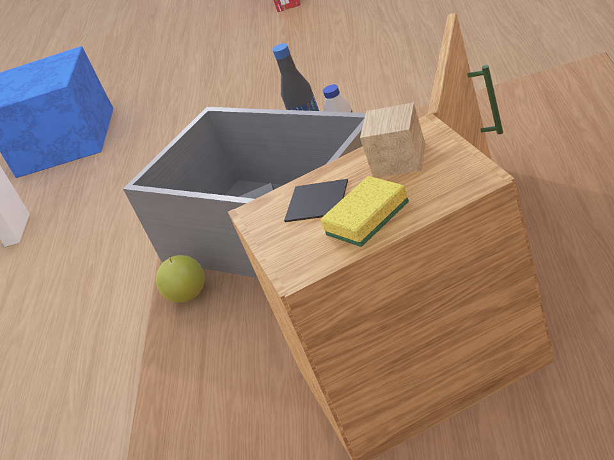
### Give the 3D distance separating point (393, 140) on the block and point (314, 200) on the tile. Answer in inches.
4.9

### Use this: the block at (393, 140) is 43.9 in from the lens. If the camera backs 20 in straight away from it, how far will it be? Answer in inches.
63.9

